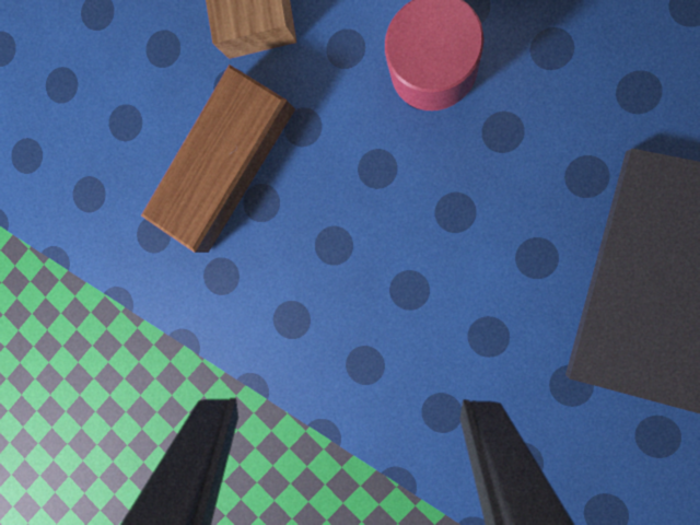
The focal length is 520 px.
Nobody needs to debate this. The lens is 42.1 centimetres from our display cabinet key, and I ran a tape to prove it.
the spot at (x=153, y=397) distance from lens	24.1 centimetres
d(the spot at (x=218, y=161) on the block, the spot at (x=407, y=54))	8.6 centimetres
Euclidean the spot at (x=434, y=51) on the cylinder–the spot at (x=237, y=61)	9 centimetres
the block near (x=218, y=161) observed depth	21.5 centimetres
